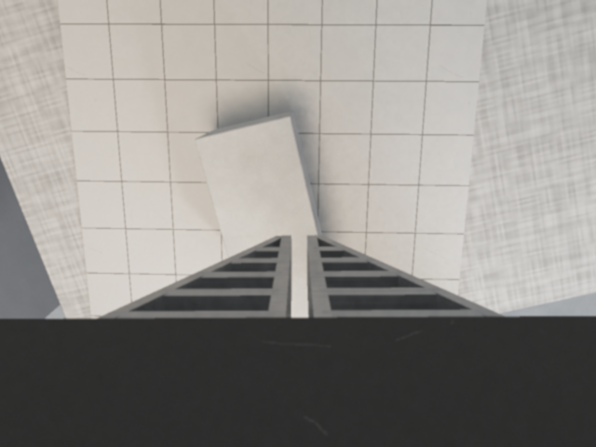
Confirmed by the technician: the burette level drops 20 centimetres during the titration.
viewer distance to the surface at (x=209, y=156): 40 centimetres.
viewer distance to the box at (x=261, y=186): 41 centimetres.
